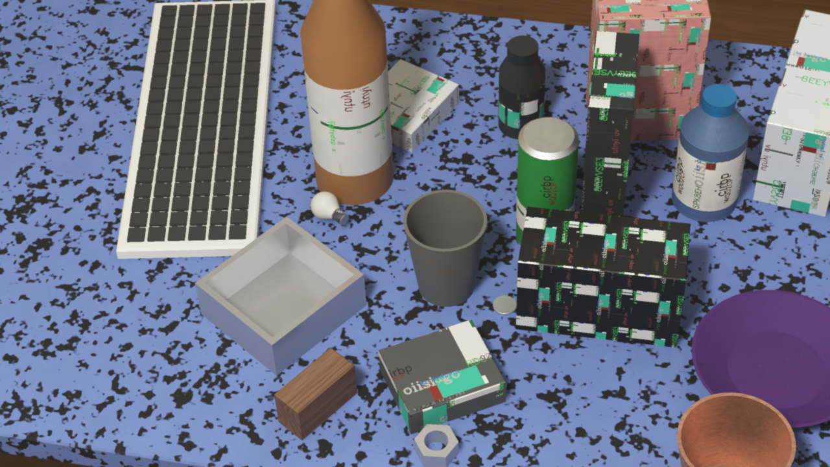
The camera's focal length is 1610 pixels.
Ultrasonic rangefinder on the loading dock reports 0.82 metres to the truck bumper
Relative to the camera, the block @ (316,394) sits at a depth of 1.34 metres.
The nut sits 1.35 metres from the camera.
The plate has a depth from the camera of 1.41 metres.
